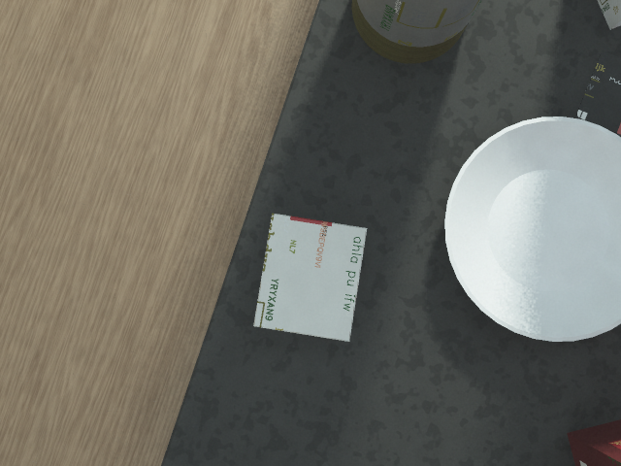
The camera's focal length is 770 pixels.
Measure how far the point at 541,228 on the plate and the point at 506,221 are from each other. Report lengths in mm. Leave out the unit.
27
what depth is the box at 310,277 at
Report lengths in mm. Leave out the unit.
534
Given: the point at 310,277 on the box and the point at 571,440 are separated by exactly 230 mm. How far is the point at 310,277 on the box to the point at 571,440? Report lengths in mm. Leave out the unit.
230
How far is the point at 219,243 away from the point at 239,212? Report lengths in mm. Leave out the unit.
69
